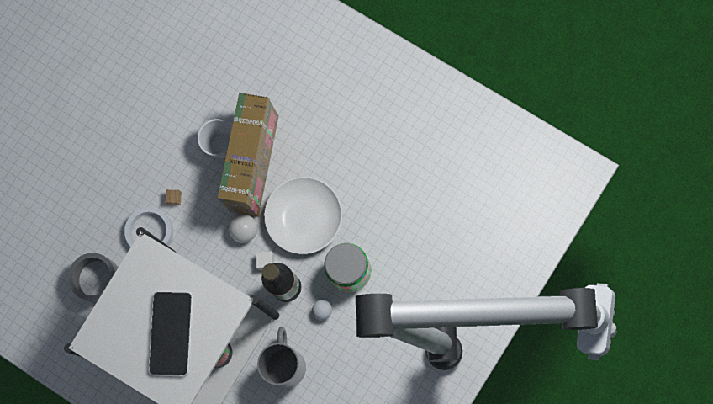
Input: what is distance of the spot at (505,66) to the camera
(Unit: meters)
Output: 3.74 m or so.
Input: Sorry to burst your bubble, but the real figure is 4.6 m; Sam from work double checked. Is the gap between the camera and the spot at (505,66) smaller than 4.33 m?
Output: no
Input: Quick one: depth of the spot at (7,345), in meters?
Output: Depth: 3.51 m.
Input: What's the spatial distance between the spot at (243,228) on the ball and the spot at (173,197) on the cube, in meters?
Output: Straight line: 0.2 m.
